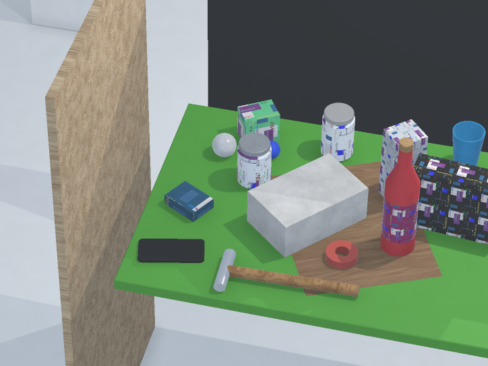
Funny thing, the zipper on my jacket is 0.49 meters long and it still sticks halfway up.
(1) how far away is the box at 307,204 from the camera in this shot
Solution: 4.25 meters.
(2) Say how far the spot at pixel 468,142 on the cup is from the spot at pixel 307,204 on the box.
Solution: 0.42 meters.
